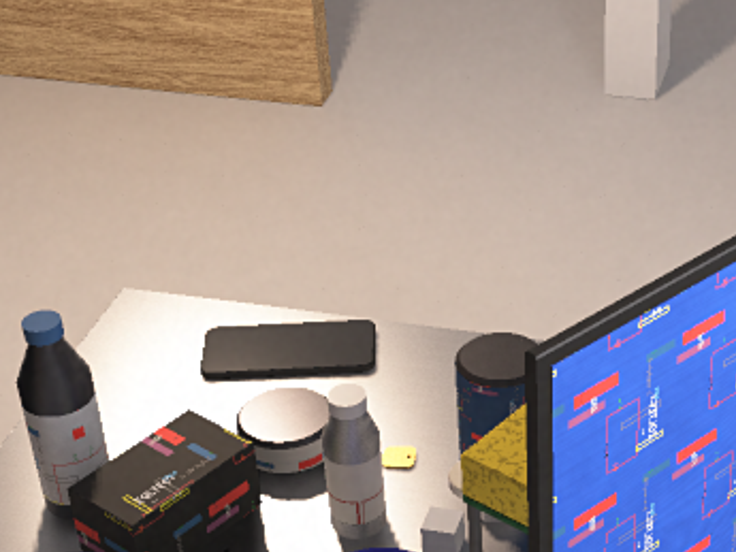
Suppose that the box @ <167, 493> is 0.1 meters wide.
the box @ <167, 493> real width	0.1 meters.
